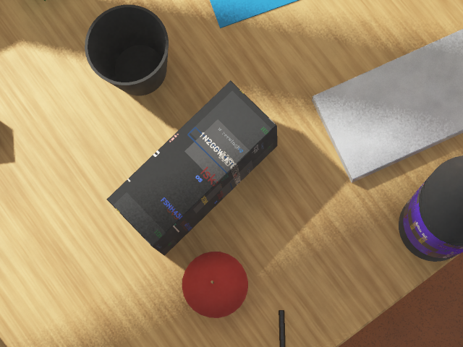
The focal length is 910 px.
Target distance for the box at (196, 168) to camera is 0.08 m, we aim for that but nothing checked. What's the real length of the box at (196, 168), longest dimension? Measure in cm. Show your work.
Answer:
Distance from the camera ≈ 89.6 cm
Endpoints: (134, 227), (258, 108)
Span in pixels = sqrt((258 - 134)^2 + (227 - 108)^2) = 172 px
Actual span = distance from the camera * span in pixels / focal length = 89.6 * 172 / 910 = 16.9 cm
